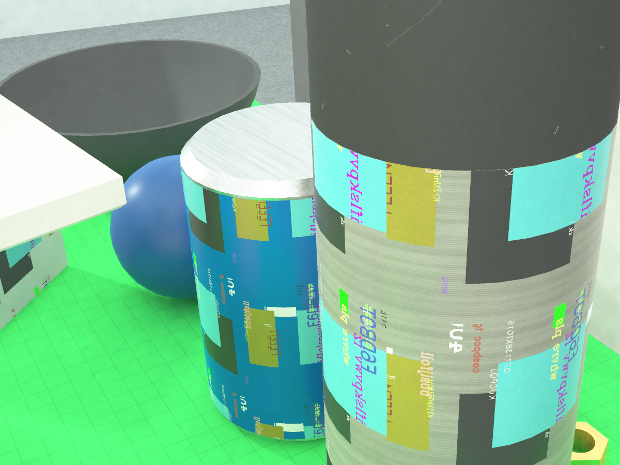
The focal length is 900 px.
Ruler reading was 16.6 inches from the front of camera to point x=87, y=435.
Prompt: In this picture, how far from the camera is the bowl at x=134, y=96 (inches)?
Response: Roughly 28.8 inches.

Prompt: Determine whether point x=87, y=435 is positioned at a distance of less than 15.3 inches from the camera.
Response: No.

